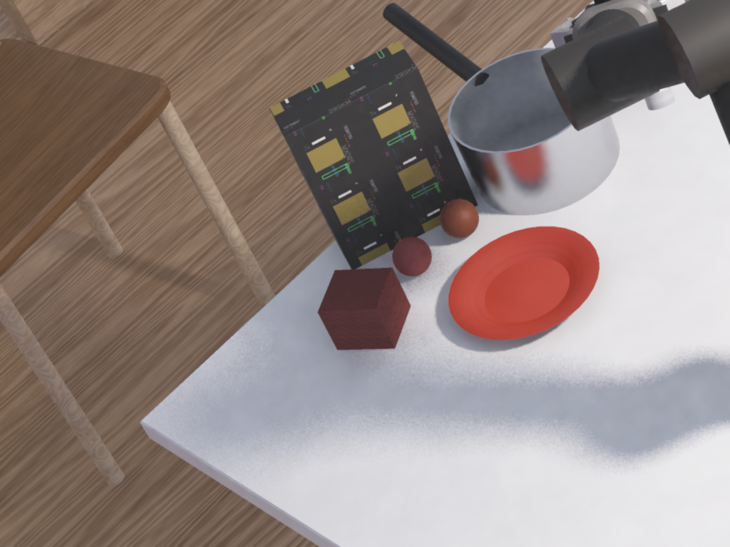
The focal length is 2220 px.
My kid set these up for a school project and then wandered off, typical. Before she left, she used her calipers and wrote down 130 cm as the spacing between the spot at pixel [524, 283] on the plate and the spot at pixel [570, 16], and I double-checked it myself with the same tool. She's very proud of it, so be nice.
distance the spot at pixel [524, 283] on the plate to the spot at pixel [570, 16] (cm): 130
